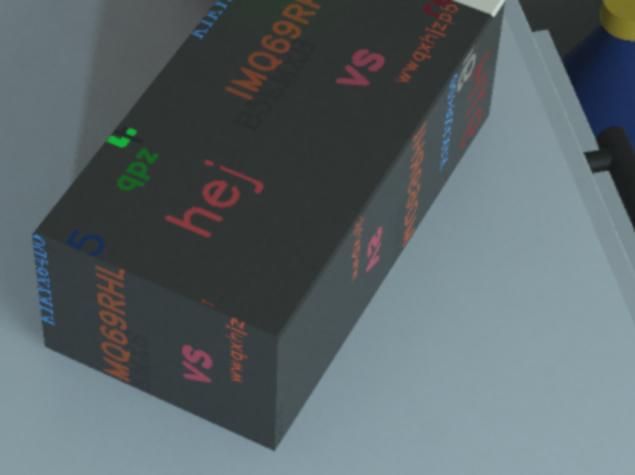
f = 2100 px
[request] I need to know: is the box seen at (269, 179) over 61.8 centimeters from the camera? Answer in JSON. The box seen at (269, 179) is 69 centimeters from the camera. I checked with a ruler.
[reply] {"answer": true}
